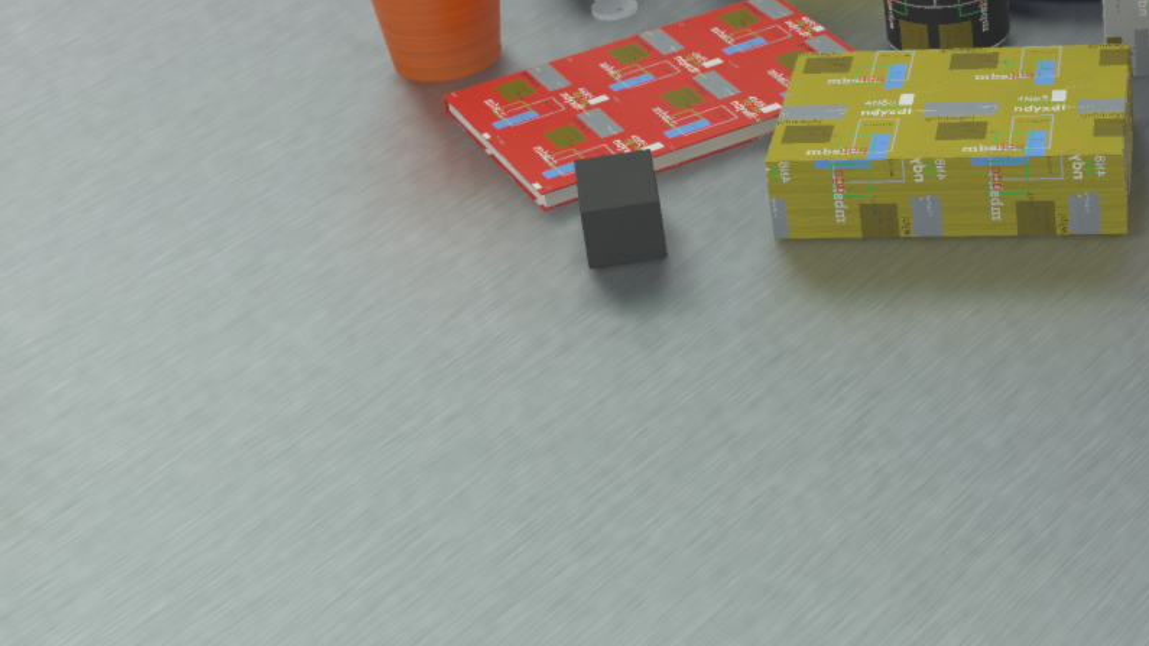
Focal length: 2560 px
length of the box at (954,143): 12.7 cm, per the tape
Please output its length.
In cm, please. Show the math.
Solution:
True size ≈ 12.7 cm (from the question)
There's nothing to calculate: the length is 12.7 cm.
